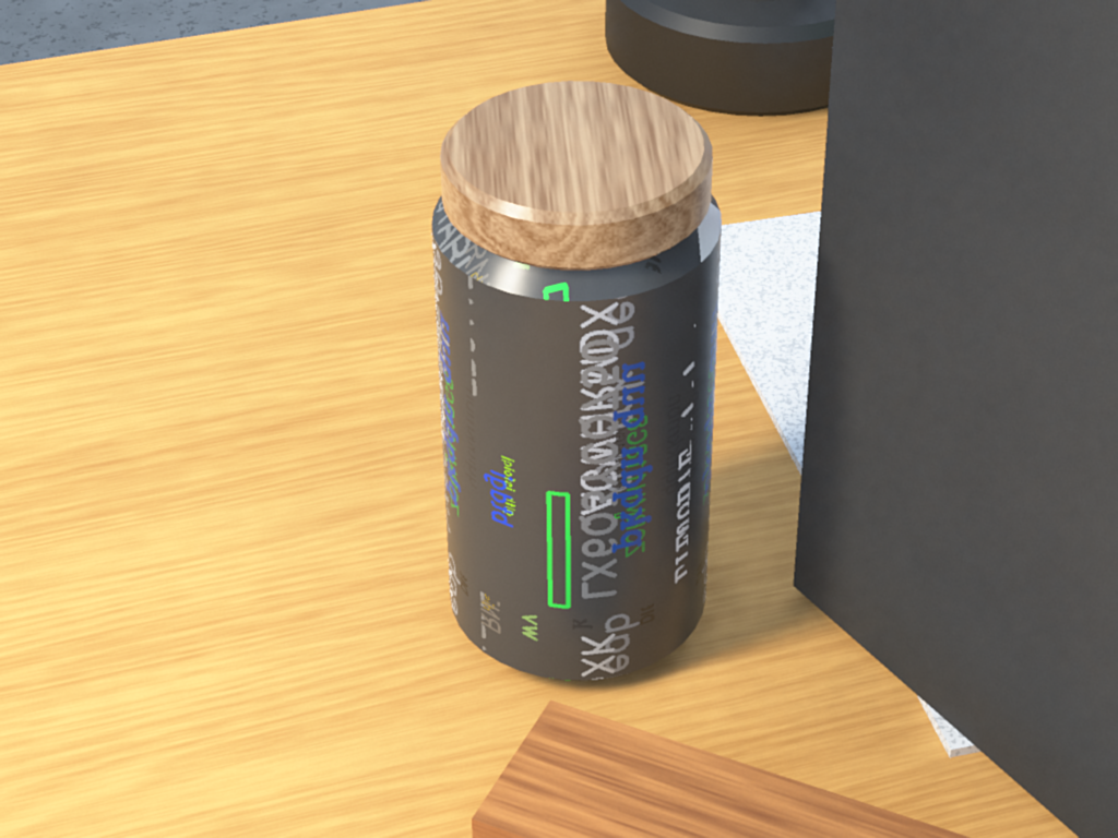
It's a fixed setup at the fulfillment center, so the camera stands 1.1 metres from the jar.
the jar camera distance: 1.1 metres
